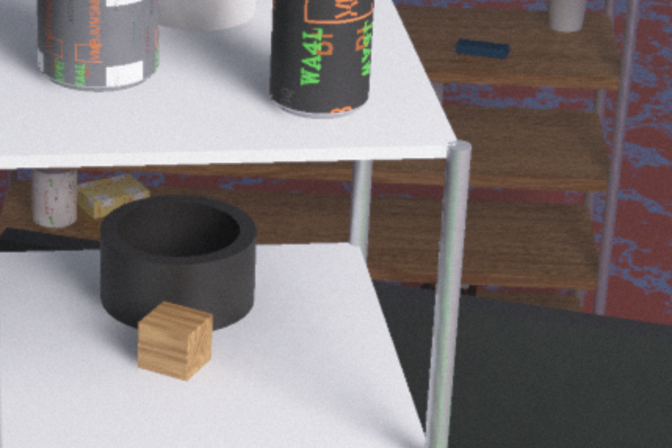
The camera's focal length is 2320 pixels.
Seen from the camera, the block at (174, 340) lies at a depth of 1.35 metres.
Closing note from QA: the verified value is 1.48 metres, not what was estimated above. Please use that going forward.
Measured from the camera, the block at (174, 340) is 1.48 metres away.
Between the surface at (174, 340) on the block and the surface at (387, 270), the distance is 2.09 metres.
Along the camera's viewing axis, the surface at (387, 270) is 3.56 metres out.
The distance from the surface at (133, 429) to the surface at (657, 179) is 3 metres.
